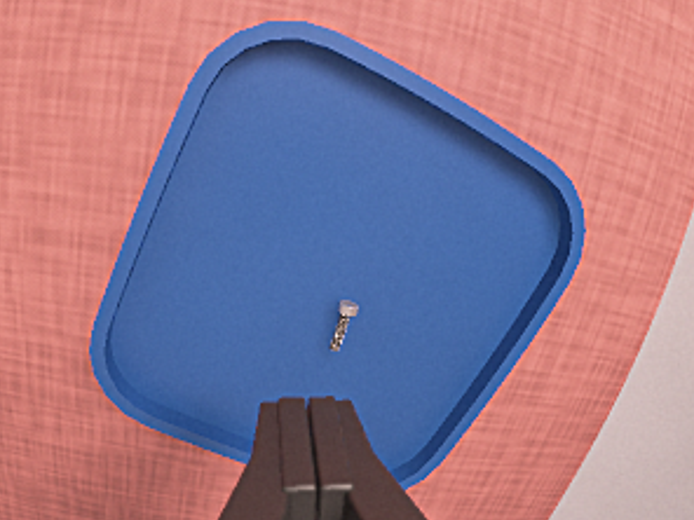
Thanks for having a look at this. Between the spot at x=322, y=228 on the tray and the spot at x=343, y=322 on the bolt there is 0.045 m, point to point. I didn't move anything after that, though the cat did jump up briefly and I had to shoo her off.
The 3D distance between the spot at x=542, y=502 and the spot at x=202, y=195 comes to 0.294 m.
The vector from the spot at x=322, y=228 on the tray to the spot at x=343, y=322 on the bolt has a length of 0.045 m.
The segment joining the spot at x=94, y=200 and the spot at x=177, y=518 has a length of 0.201 m.
